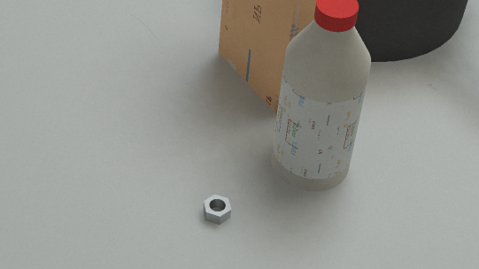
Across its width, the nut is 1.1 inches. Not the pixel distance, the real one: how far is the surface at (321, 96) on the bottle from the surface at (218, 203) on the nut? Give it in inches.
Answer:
roughly 6.3 inches
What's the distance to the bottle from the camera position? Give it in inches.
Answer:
roughly 39.8 inches
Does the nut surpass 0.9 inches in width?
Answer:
yes
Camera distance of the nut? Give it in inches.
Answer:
roughly 42.3 inches
